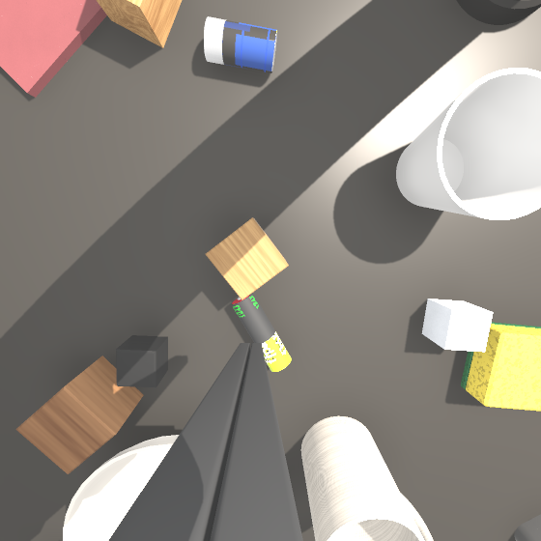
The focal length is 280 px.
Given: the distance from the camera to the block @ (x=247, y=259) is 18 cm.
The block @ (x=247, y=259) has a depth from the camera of 18 cm.
